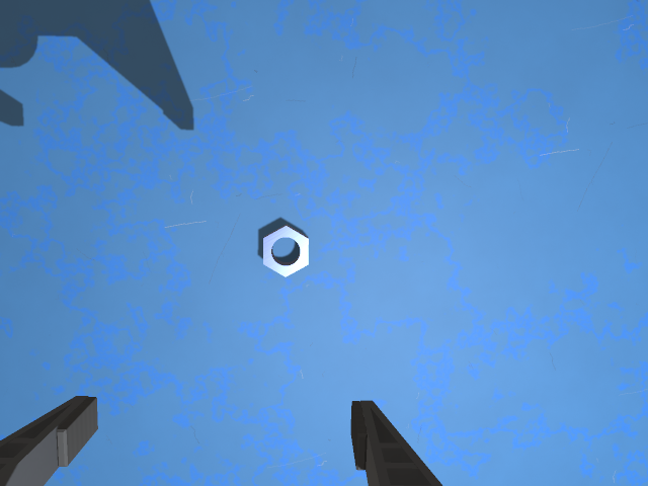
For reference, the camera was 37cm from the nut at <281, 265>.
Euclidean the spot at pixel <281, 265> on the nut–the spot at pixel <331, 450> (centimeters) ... 15.5
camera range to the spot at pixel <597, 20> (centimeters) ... 38
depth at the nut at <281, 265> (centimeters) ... 37
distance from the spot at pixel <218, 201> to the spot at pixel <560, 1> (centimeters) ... 29.1
